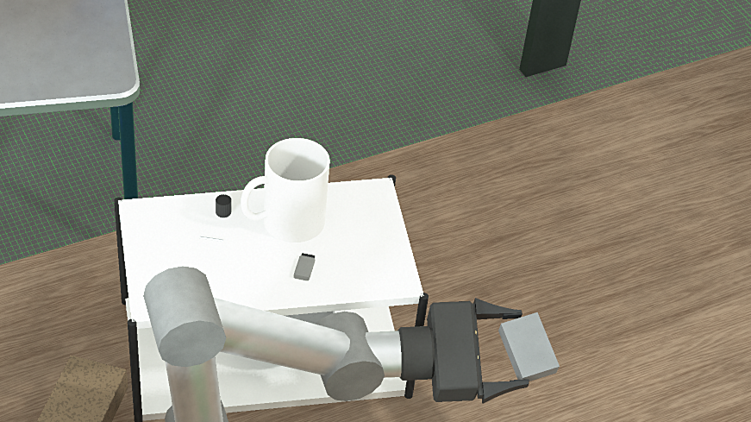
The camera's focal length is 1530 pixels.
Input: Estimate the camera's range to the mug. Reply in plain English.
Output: 6.6 feet from the camera.
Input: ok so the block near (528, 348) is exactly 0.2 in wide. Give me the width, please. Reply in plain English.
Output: Roughly 0.2 feet. The 0.2 in figure must have the wrong number or unit.
